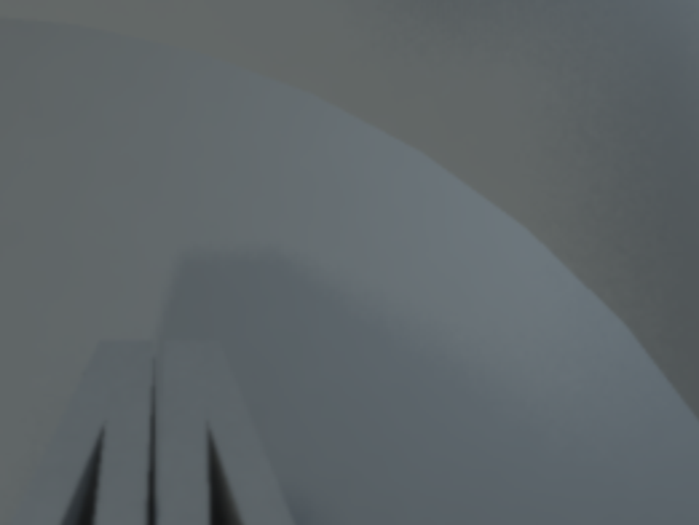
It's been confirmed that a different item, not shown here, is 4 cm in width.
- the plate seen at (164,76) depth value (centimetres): 14.3
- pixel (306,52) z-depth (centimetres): 14.5
